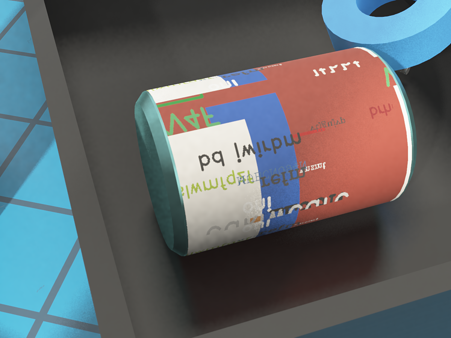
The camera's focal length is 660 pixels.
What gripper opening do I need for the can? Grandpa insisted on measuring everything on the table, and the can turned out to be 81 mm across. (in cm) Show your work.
True size ≈ 8.1 cm (from the question)
There's nothing to calculate: the width is 8.1 cm.
